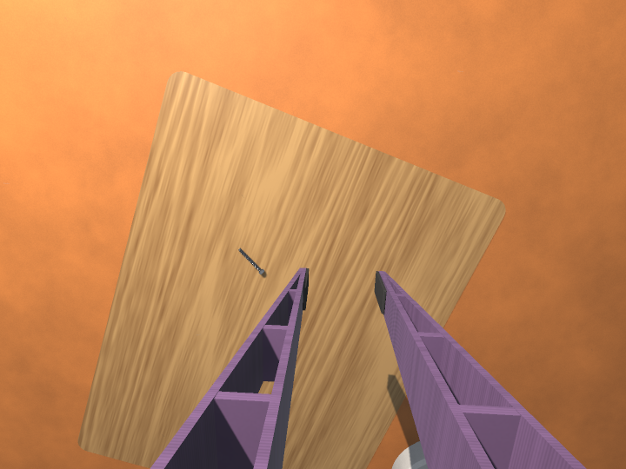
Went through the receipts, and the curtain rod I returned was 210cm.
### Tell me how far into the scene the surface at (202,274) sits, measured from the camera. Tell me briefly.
The surface at (202,274) sits 26.7cm from the camera.

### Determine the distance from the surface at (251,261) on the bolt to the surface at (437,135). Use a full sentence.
The 3D distance between the surface at (251,261) on the bolt and the surface at (437,135) comes to 17.1cm.

